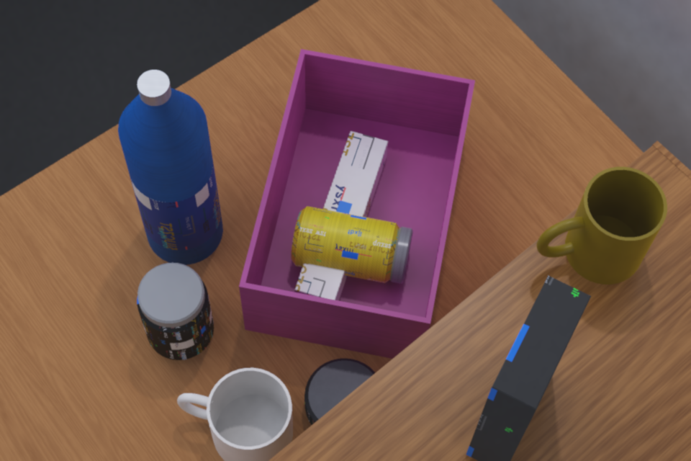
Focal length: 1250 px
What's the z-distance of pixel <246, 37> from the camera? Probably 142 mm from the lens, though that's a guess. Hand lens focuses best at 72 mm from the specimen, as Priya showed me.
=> 2414 mm
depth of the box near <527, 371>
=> 892 mm
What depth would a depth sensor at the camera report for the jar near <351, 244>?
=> 1363 mm
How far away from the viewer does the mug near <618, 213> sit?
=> 1127 mm
